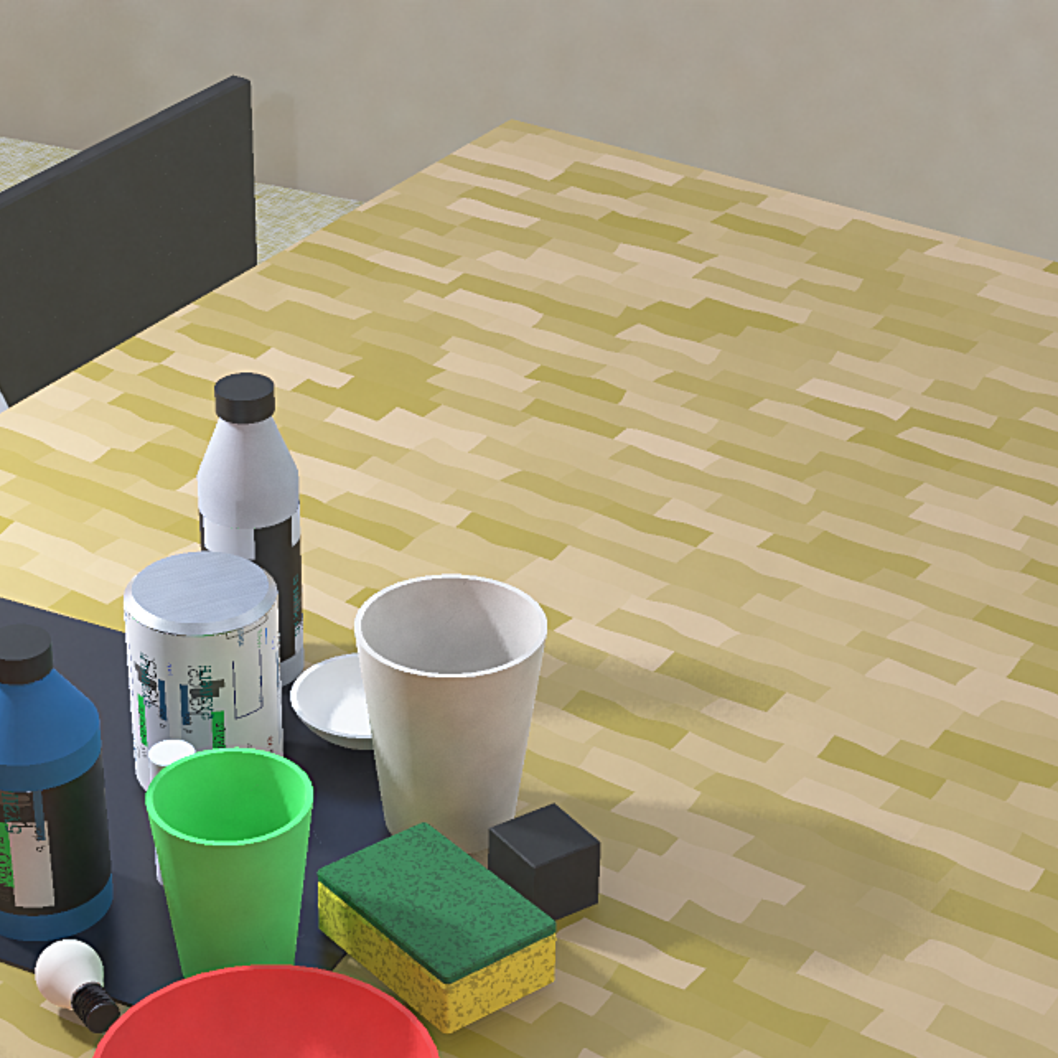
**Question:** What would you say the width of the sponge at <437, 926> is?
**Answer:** 0.07 m

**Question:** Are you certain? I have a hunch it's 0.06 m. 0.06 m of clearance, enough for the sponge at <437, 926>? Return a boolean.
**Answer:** false

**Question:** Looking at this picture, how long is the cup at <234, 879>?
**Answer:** 0.1 m

